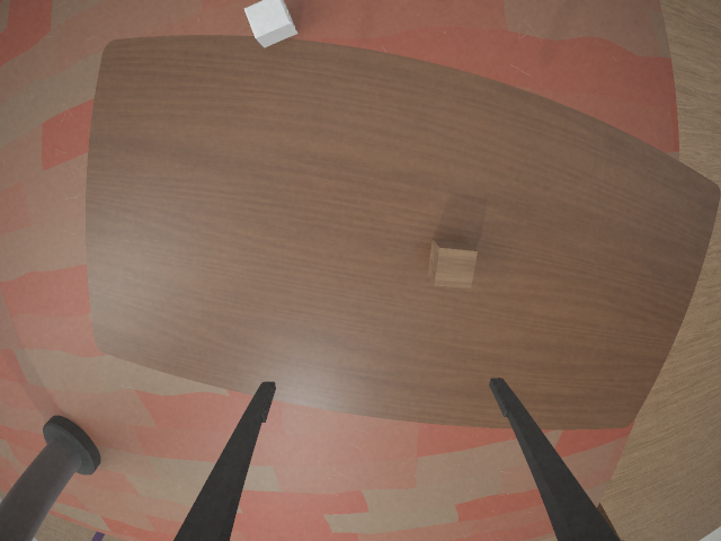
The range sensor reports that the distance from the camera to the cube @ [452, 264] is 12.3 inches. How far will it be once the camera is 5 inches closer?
That would be 7.3 inches.
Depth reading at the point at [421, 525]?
Relative to the camera, the point at [421, 525] sits at a depth of 18.8 inches.
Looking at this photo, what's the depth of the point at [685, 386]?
Seen from the camera, the point at [685, 386] lies at a depth of 74.7 inches.
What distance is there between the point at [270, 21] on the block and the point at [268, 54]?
Taking depth into account, the point at [270, 21] on the block and the point at [268, 54] are 1.6 inches apart.
